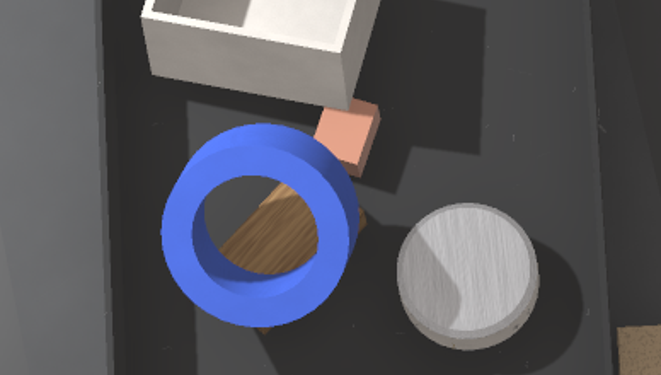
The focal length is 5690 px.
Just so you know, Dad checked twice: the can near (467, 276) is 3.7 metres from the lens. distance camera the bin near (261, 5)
3.78 metres

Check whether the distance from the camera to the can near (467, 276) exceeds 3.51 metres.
yes

